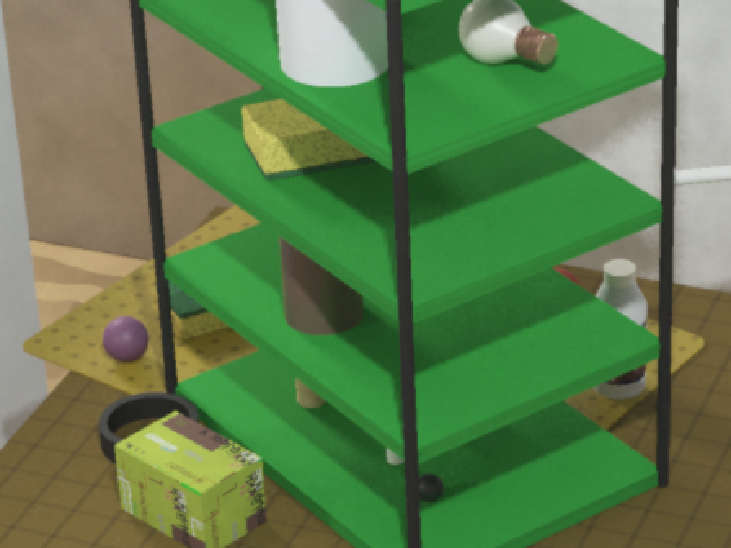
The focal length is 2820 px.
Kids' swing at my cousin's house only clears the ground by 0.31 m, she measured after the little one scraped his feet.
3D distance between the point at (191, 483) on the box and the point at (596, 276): 0.58 m
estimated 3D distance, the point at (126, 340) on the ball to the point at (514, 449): 0.41 m
